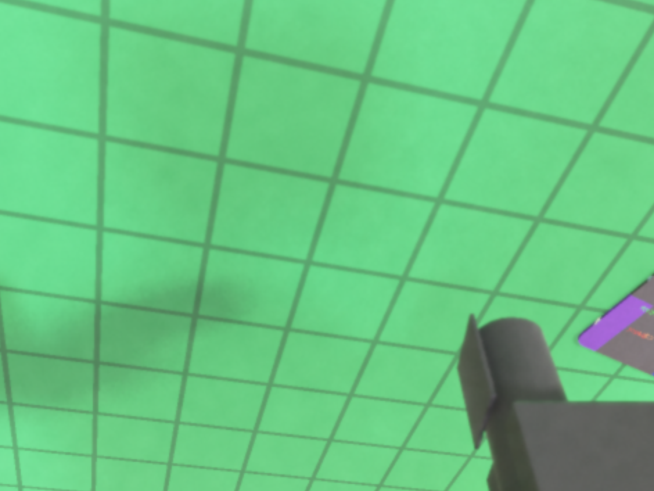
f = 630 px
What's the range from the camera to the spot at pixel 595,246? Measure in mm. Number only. 141
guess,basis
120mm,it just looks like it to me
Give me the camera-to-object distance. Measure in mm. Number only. 141
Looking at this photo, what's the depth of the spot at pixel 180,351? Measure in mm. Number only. 159
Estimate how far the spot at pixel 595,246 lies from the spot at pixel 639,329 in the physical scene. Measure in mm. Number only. 33
